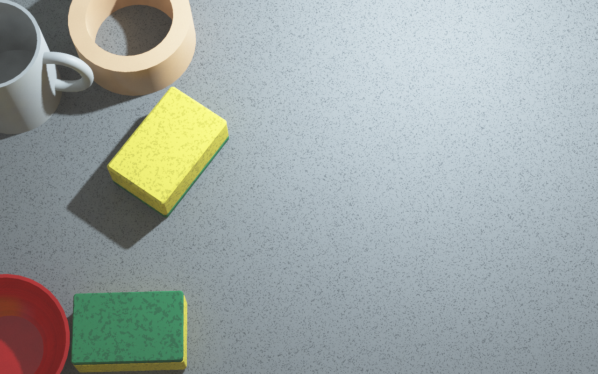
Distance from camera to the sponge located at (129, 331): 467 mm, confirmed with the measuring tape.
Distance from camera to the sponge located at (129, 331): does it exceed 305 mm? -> Yes
